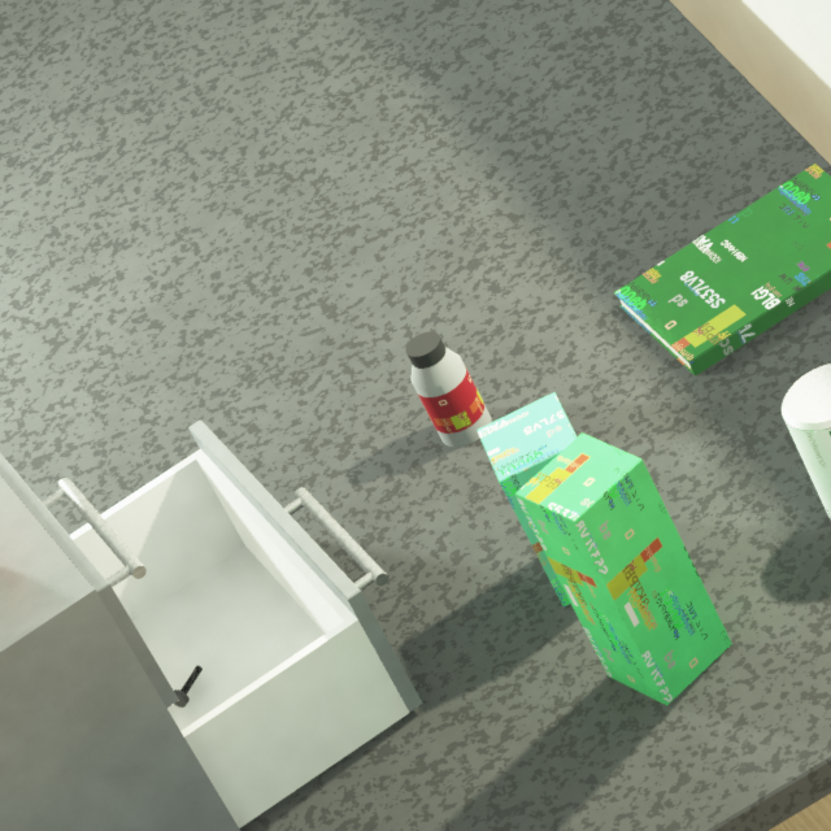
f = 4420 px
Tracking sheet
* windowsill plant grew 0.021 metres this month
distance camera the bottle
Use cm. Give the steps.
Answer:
Actual size ~ 9.9 cm
Opposite edges: (419, 336), (472, 441)
Size in the image = sqrt((472 - 419)**2 + (441 - 336)**2) = 118 px
Depth = focal length * actual size / size in the image = 4420 * 9.9 / 118 = 370.8 cm
